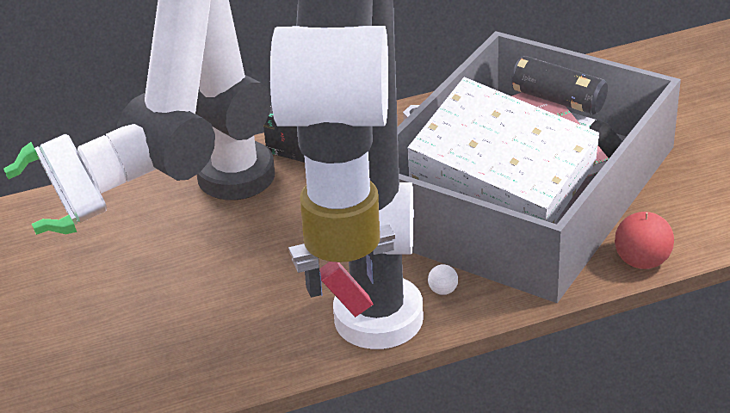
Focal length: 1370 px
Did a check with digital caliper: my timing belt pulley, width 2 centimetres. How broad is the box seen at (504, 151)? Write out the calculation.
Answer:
Depth ≈ 186.3 cm
Opposite edges: (427, 123), (579, 185)
Size in pixels = √((579 − 427)² + (185 − 123)²) = 164 px
Real size = depth × size in pixels / focal length = 186.3 × 164 / 1370 = 22.3 cm
